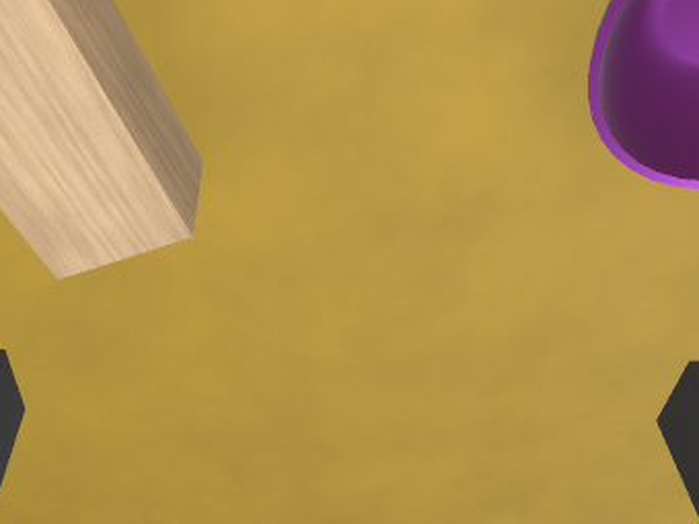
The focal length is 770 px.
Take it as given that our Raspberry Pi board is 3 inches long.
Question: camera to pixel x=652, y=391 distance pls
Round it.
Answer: ~14 inches

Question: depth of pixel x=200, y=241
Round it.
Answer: ~11 inches

